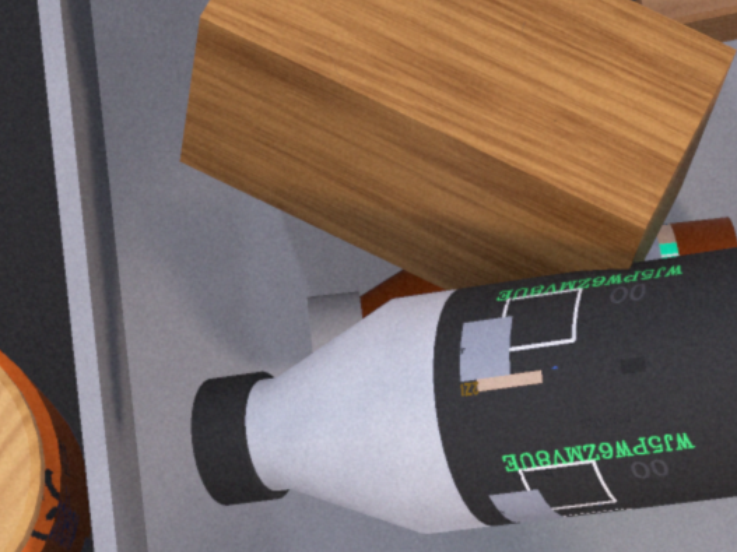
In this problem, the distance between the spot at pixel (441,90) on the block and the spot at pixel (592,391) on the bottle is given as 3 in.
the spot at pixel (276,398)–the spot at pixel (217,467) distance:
0.9 in
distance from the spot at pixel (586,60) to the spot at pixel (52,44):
4.9 in
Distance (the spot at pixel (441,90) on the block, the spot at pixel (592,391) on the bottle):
3 in
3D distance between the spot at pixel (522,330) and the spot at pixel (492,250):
1.3 in
